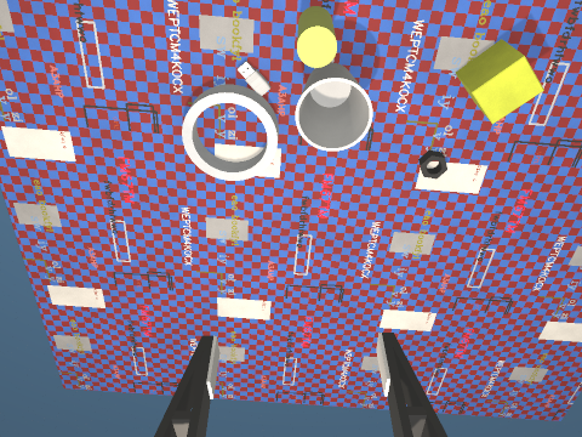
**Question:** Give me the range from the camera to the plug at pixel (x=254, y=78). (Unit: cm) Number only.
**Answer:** 46

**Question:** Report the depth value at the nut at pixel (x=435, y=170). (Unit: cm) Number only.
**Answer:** 51

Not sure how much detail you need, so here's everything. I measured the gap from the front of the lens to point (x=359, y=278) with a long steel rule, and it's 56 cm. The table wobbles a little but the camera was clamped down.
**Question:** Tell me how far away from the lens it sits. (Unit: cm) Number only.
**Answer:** 56

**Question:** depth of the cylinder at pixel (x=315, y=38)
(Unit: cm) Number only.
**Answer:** 34

